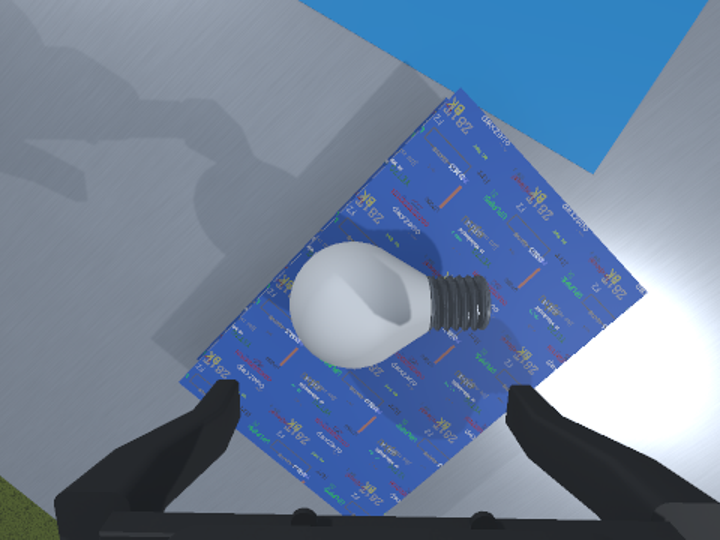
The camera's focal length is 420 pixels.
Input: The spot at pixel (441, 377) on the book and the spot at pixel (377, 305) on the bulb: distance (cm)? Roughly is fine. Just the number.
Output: 9
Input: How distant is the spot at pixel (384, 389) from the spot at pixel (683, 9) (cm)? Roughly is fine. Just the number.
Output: 25
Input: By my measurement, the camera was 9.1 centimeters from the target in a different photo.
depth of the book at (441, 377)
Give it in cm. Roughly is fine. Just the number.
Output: 24
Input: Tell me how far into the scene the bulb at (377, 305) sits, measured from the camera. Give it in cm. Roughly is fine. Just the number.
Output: 17
